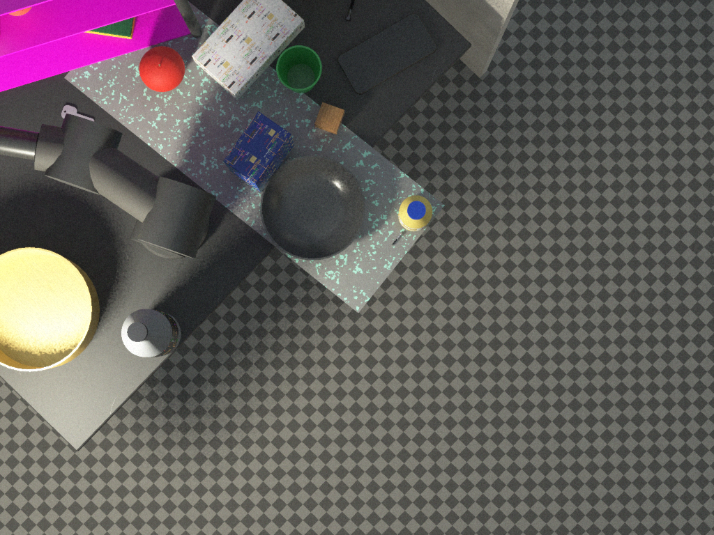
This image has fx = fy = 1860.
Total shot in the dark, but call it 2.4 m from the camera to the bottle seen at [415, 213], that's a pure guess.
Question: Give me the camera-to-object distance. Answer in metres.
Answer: about 3 m

